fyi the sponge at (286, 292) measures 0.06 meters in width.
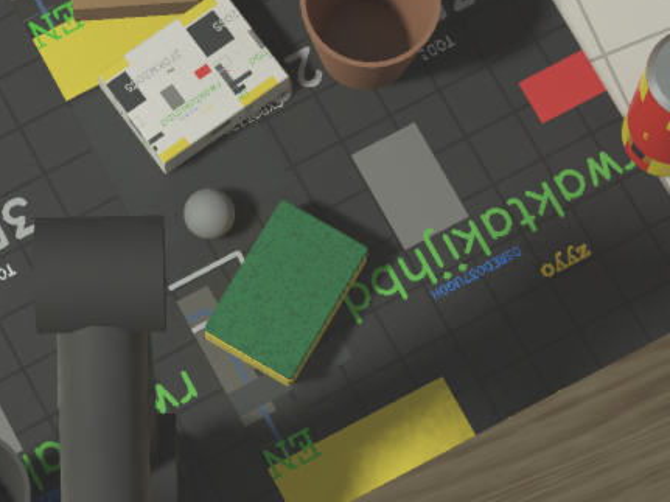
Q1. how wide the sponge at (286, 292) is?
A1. 0.06 meters

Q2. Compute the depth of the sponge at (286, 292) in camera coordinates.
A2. That's 1.91 meters.

